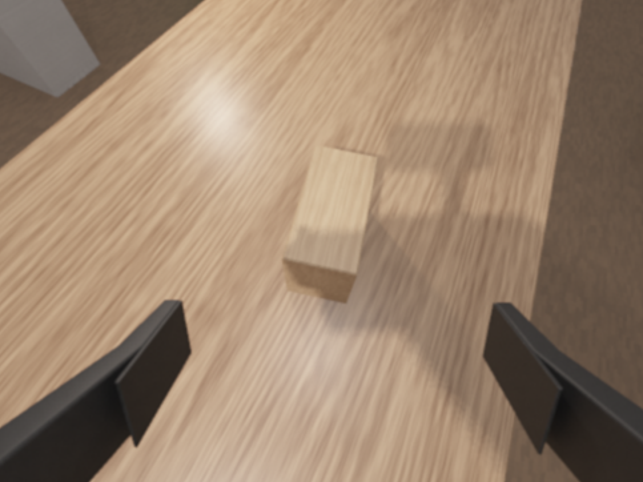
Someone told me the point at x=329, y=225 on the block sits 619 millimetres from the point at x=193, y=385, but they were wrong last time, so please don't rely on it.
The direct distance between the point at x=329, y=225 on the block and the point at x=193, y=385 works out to 175 millimetres.
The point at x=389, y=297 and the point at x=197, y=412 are 191 millimetres apart.
